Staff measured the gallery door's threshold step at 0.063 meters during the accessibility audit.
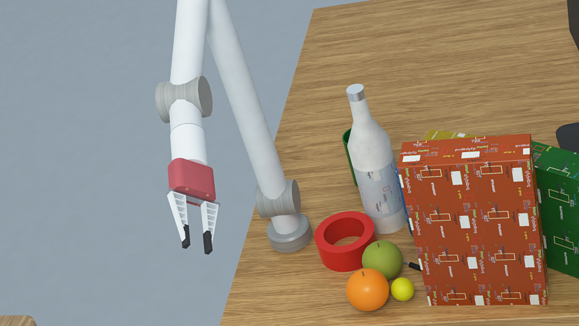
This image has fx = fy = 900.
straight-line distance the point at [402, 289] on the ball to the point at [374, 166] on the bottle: 0.2 meters
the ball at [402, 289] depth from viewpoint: 1.5 meters
